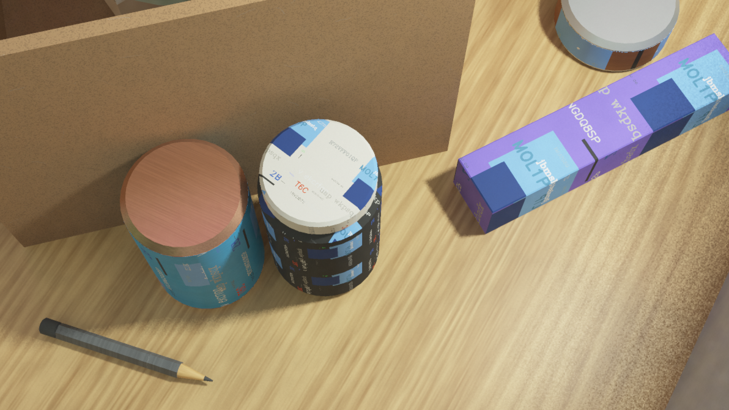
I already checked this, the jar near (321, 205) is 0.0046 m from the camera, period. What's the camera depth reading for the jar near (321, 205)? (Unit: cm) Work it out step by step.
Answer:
0.0046 m can't be right, so I'll go by the picture.
Actual size ≈ 6.9 cm
Endpoints: (260, 207), (380, 207)
Size in pixels = 380 − 260 = 120 px
Focal length ≈ 970 px
Distance = focal length × actual size / size in pixels = 970 × 6.9 / 120 = 55.8 cm
